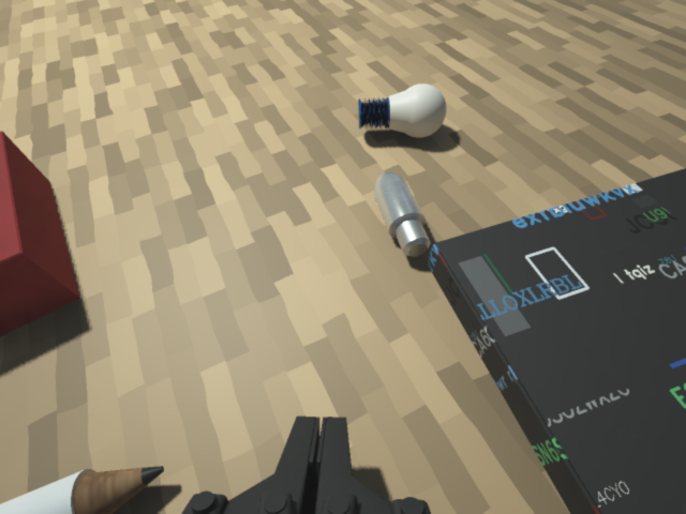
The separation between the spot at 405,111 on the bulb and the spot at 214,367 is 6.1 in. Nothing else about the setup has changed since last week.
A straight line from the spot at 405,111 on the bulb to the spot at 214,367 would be 6.1 in long.
